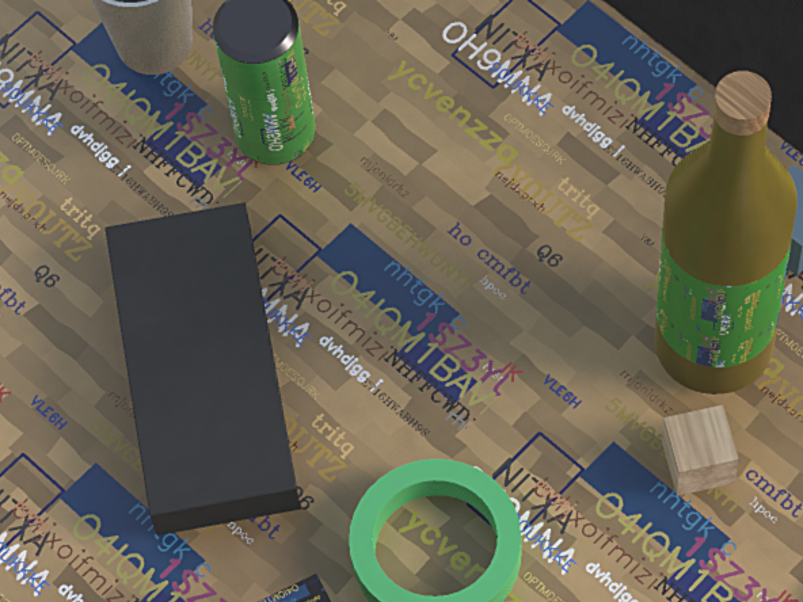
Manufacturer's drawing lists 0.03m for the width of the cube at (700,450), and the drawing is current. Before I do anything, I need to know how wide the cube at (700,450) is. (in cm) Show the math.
Physical span = 3.0 cm (as stated)
Answer: 3.0 cm
